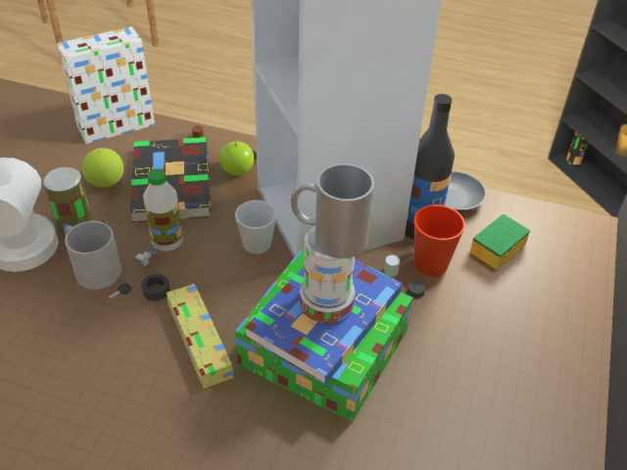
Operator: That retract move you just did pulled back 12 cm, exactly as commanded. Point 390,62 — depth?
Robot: about 110.9 cm
